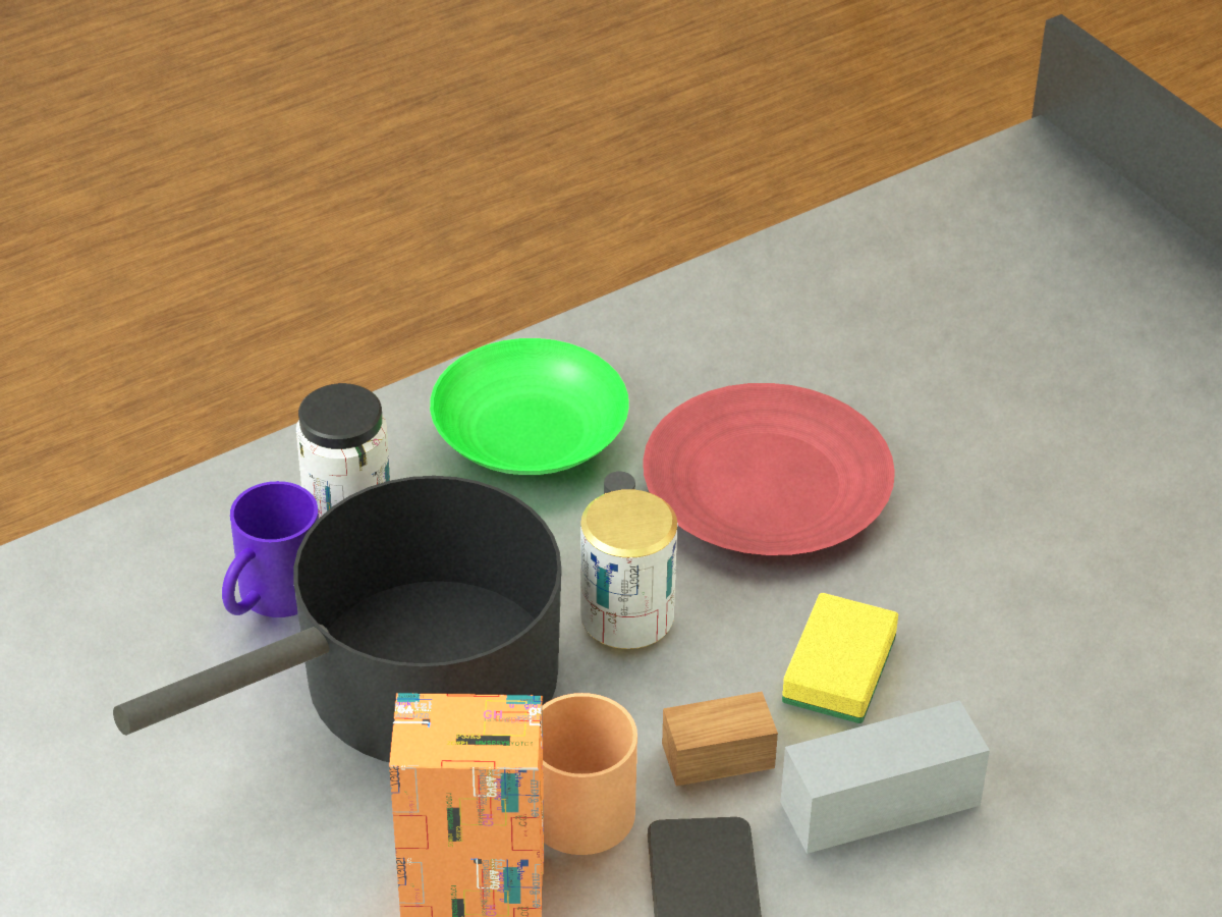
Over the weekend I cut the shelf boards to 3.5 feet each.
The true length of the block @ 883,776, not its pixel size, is 0.5 feet.
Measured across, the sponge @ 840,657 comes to 0.2 feet.
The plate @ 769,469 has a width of 0.7 feet.
